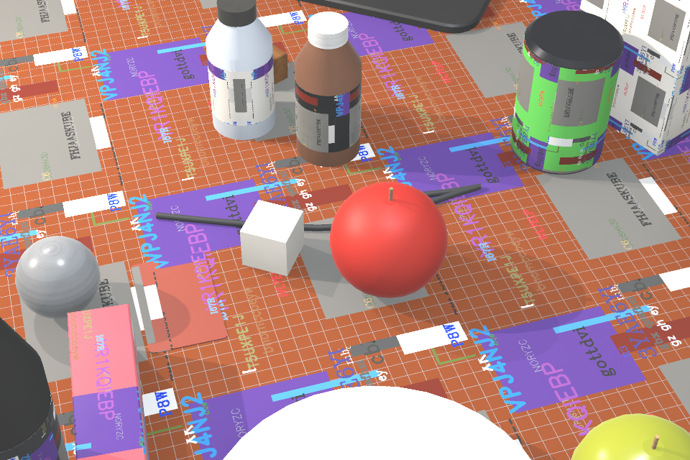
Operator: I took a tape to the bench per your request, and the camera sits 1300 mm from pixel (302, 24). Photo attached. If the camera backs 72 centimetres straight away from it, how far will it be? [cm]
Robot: 202 centimetres
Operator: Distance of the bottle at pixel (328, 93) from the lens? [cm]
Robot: 106.3 centimetres
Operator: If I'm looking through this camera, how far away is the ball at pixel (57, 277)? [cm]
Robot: 93.5 centimetres
